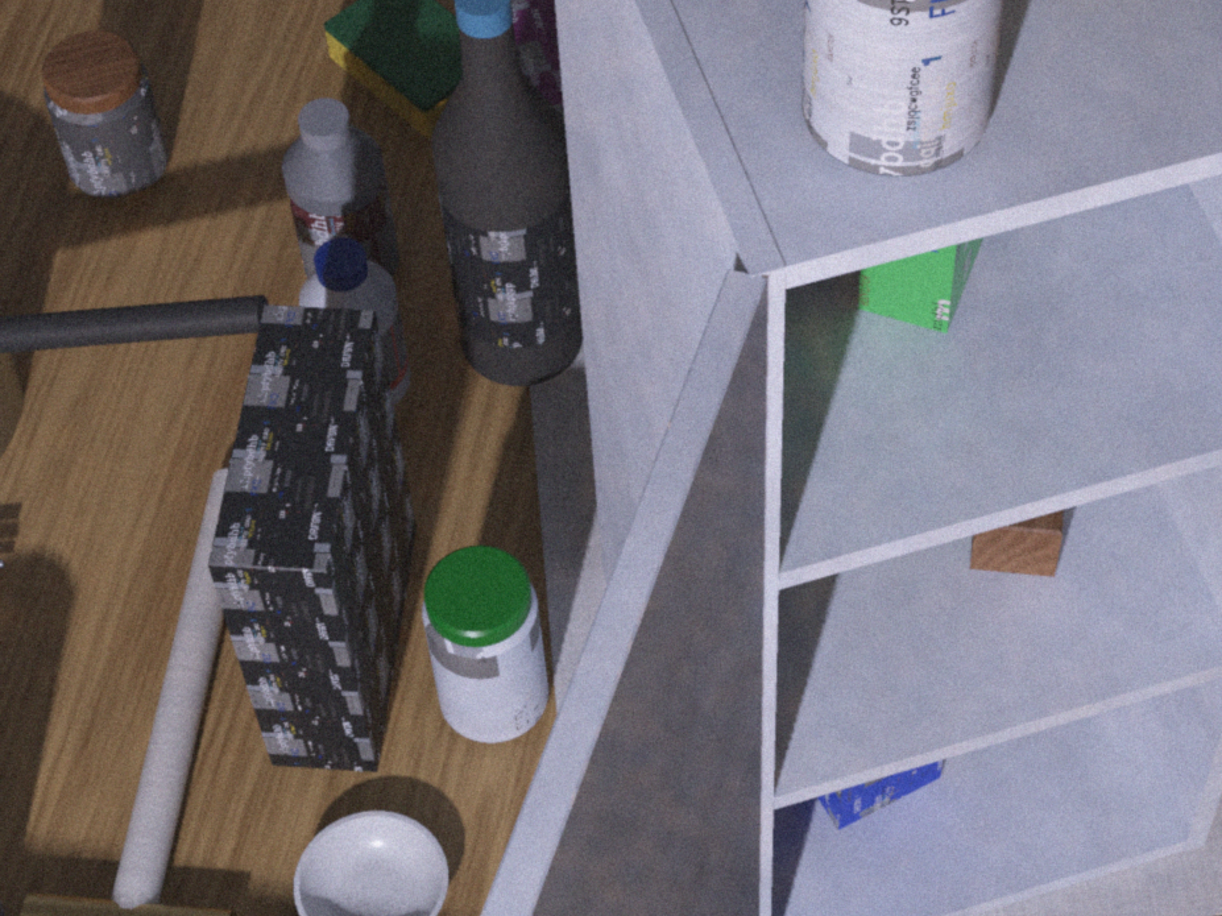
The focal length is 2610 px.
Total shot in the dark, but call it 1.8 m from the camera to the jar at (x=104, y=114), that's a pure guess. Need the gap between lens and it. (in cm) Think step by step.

Actual size ≈ 6.4 cm
Edges: (56, 130), (154, 98)
Apparent size = √((154 − 56)² + (130 − 98)²) = 103 px
Distance = focal length × actual size ÷ apparent size = 2610 × 6.4 ÷ 103 = 162.2 cm
